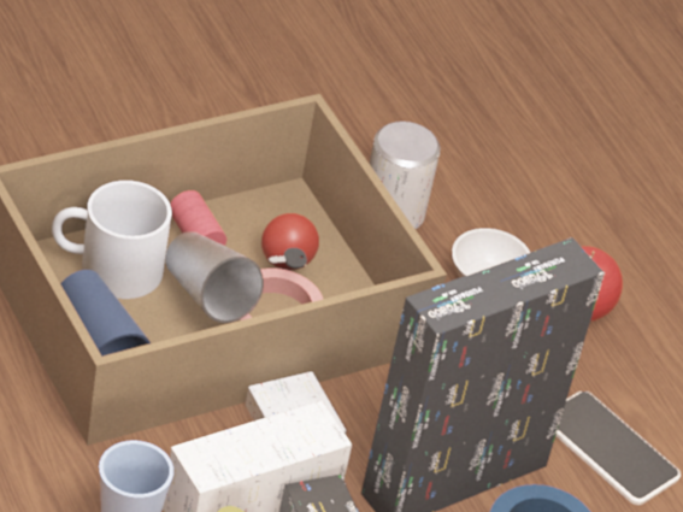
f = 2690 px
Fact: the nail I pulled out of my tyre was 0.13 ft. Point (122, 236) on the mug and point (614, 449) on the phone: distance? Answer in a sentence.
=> The distance from point (122, 236) on the mug to point (614, 449) on the phone is 1.9 ft.
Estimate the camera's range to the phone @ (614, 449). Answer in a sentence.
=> The phone @ (614, 449) sits 9.3 ft from the camera.
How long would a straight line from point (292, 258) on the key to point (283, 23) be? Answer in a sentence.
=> A string stretched from point (292, 258) on the key to point (283, 23) would measure 1.5 ft.
